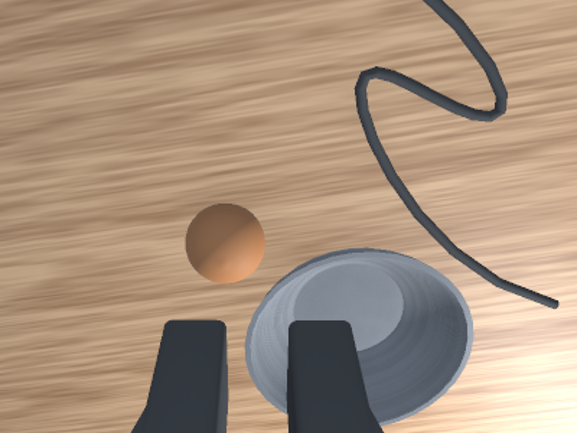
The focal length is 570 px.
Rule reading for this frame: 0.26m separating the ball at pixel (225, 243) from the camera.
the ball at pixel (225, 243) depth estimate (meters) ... 0.26
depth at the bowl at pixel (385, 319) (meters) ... 0.328
